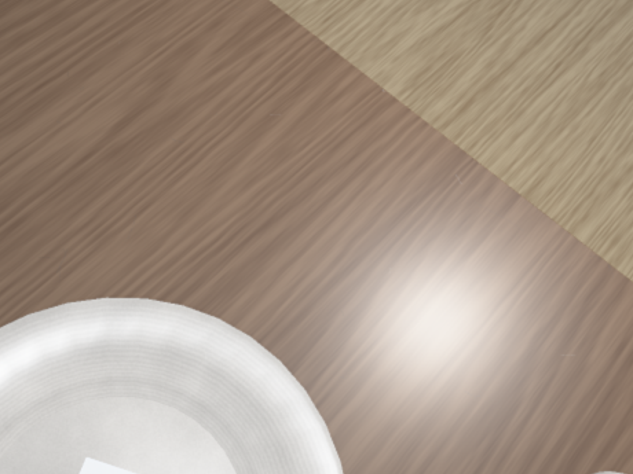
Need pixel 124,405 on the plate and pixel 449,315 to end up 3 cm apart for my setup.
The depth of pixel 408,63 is 153 cm.
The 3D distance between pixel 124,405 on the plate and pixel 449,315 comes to 17 cm.
